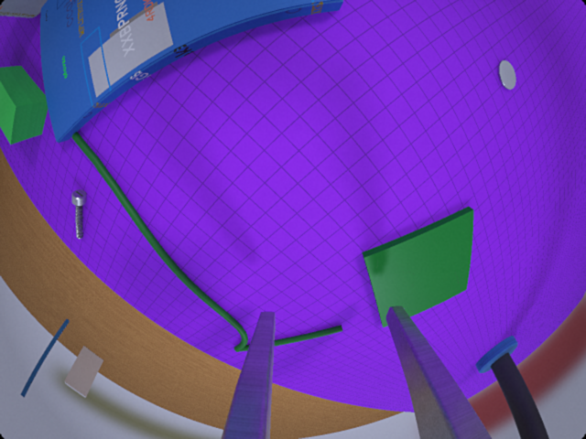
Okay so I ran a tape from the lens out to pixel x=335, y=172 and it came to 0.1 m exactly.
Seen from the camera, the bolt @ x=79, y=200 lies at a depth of 0.09 m.
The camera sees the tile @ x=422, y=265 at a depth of 0.12 m.
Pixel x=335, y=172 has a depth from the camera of 0.1 m.
